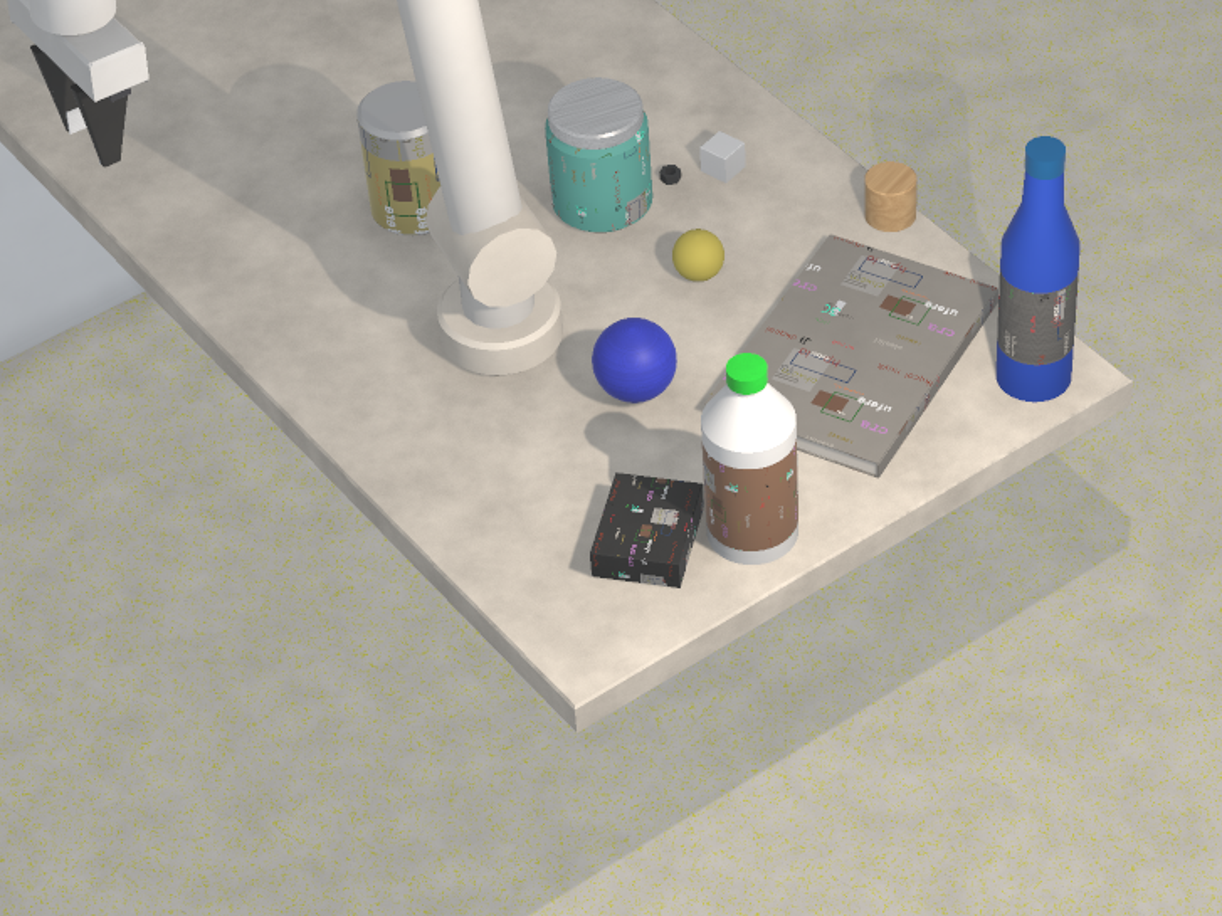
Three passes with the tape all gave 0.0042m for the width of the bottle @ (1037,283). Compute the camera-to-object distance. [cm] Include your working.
0.0042m can't be right, so I'll go by the picture.
Actual size ~ 5.8 cm
Endpoints: (1001, 266), (1078, 271)
Size in pixels = sqrt((1078 - 1001)**2 + (271 - 266)**2) = 77 px
Focal length ~ 3240 px
Distance = focal length * actual size / size in pixels = 3240 * 5.8 / 77 = 244.1 cm
